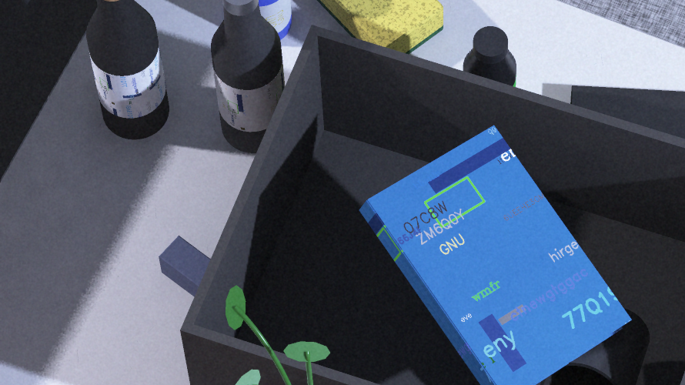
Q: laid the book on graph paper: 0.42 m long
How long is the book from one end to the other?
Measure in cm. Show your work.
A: Physical size: about 42.0 cm (as stated)
Answer: 42.0 cm
